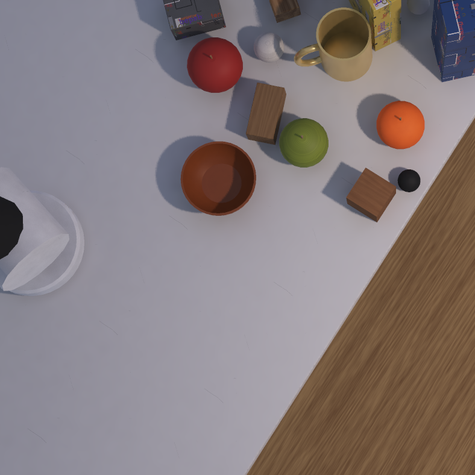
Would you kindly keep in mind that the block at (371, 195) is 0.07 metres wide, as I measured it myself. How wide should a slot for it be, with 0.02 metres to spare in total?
That would be 0.09 metres.
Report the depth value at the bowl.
That's 2.62 metres.
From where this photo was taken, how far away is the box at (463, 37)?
2.38 metres from the camera.
